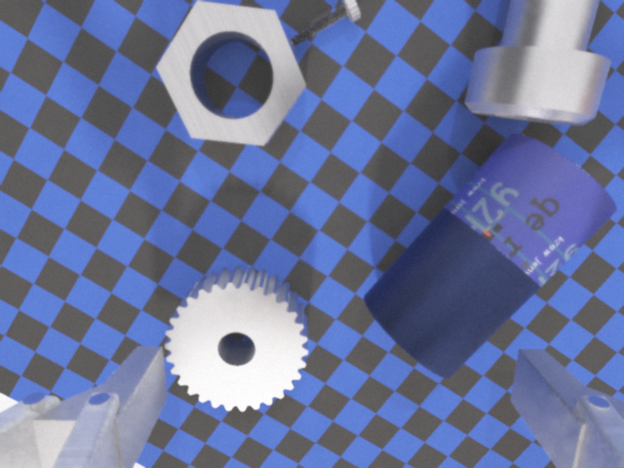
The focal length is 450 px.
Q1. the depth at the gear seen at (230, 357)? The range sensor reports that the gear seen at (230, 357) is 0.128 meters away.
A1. 0.128 meters

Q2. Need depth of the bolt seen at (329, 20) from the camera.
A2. 0.111 meters

